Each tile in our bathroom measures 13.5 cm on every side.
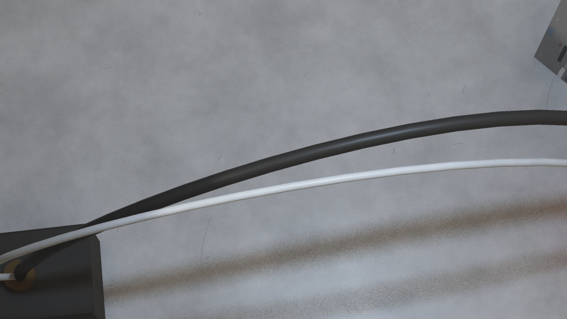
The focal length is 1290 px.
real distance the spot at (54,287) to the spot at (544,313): 38 cm.
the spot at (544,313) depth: 101.6 cm.
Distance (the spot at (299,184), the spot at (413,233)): 29.7 cm.
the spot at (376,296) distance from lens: 102.1 cm.
